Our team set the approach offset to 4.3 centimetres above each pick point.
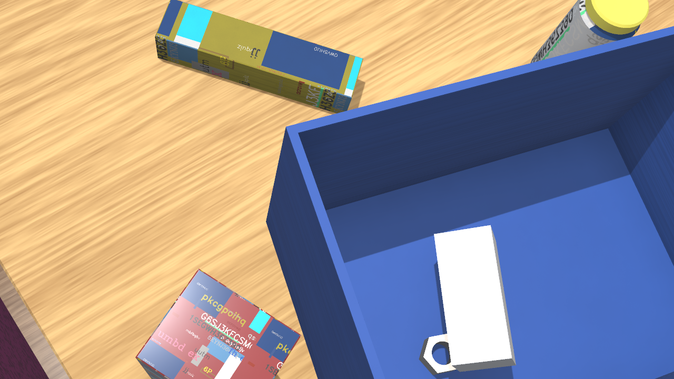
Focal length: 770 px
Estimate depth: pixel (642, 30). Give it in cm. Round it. Approx. 87 centimetres
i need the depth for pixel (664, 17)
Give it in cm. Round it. Approx. 88 centimetres
